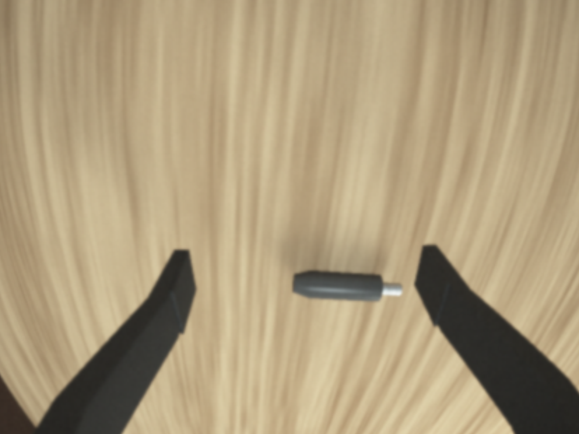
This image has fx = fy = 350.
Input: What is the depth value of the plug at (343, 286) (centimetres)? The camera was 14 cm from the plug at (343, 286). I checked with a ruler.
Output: 14 cm
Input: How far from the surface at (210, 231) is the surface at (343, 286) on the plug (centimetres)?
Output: roughly 6 cm
